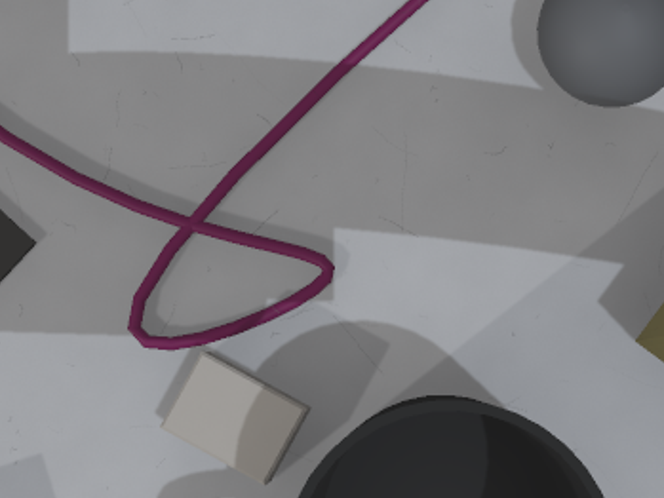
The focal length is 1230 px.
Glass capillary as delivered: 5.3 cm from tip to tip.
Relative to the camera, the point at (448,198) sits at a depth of 44.6 cm.
